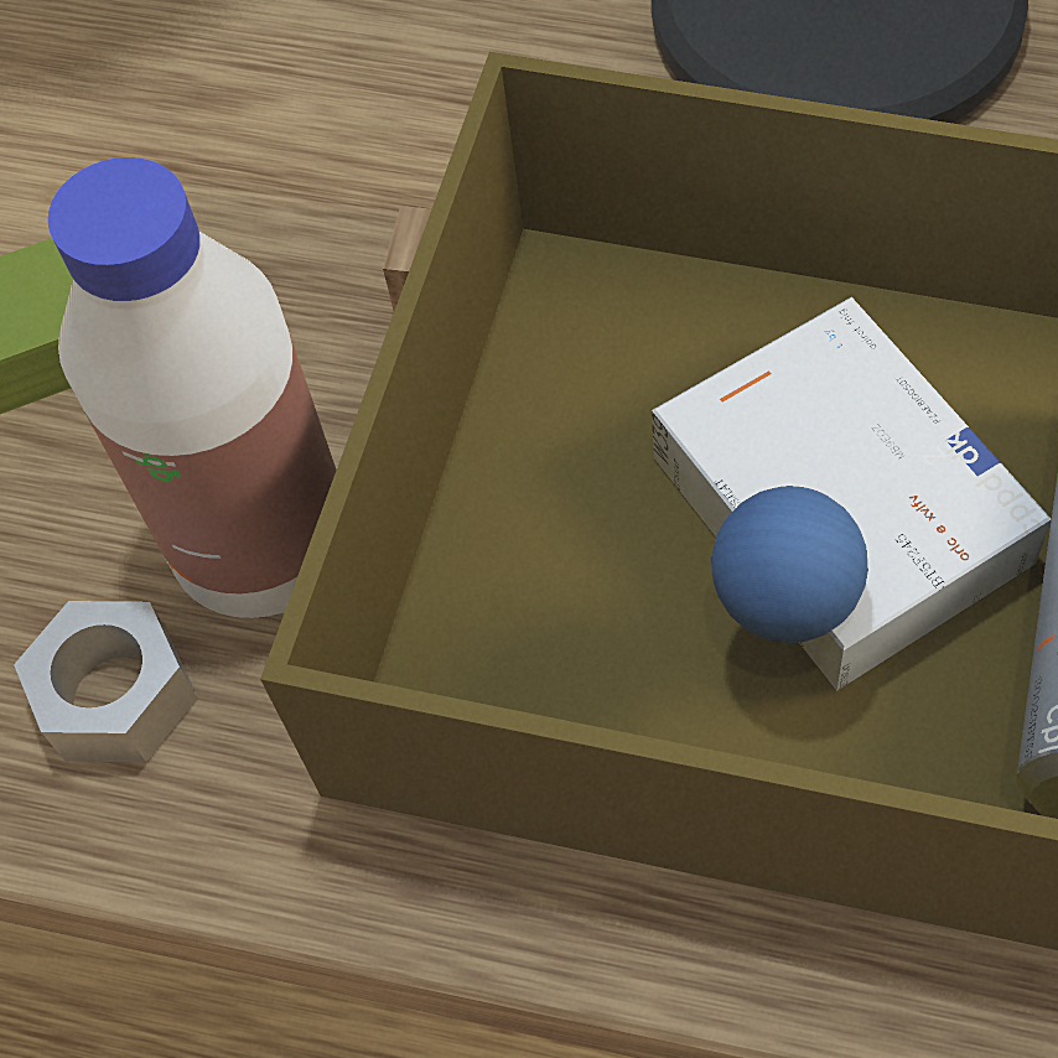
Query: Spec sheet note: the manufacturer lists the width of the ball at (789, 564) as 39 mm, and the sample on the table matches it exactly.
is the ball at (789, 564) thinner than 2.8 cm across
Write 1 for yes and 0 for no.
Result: 0
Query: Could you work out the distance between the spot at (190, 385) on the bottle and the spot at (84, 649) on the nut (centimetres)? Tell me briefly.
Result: Straight line: 11.3 cm.
